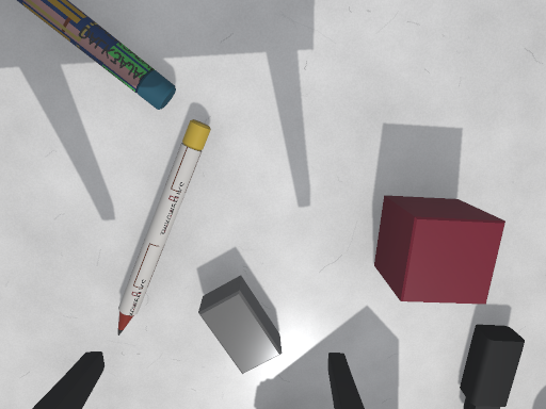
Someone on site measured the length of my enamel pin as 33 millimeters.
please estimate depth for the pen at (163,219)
Approximately 171 millimeters.

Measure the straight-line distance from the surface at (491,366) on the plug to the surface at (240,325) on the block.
roughly 136 millimeters

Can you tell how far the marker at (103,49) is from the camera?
Its depth is about 148 millimeters.

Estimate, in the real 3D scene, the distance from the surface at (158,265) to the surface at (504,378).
194 millimeters or so.

